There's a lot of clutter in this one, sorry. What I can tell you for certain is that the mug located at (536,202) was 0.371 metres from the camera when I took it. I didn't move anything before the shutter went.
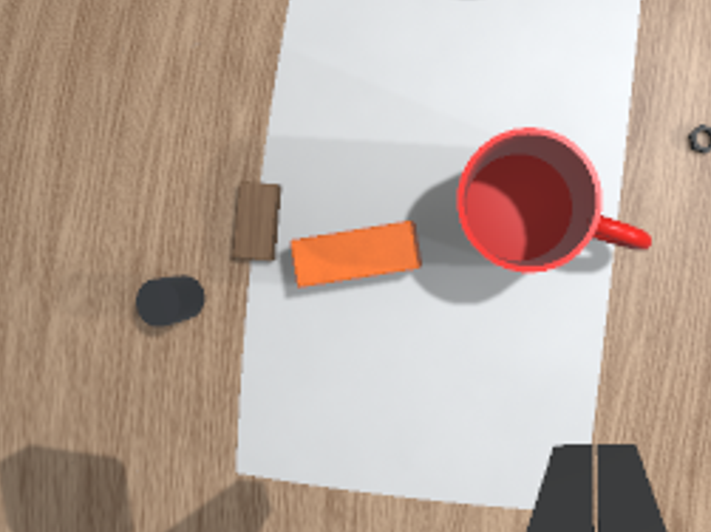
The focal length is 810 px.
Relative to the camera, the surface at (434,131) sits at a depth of 0.38 metres.
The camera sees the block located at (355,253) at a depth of 0.356 metres.
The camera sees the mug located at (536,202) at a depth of 0.371 metres.
